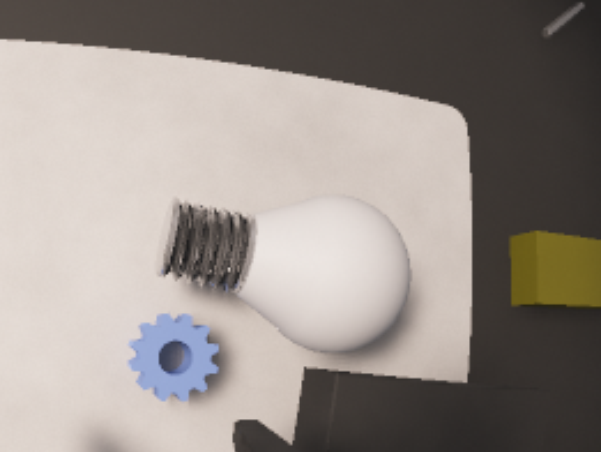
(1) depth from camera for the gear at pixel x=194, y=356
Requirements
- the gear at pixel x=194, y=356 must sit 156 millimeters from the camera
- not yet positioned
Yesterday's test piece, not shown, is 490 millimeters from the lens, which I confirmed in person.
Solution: ~182 millimeters.
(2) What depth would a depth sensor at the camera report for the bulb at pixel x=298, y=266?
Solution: ~170 millimeters.
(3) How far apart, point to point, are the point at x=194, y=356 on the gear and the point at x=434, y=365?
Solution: ~104 millimeters.
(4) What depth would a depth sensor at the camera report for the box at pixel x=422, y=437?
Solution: ~193 millimeters.
